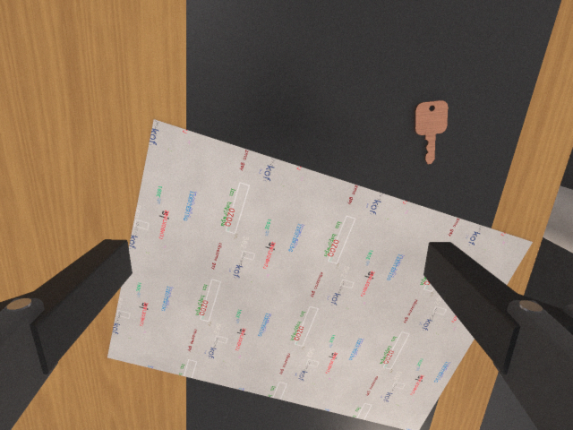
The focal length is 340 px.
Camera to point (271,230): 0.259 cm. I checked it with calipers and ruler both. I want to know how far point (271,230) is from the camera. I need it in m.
It looks closer to 0.259 m, so I'd double-check that 0.259 cm.

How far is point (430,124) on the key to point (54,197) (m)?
0.274 m

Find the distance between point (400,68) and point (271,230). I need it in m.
0.143 m

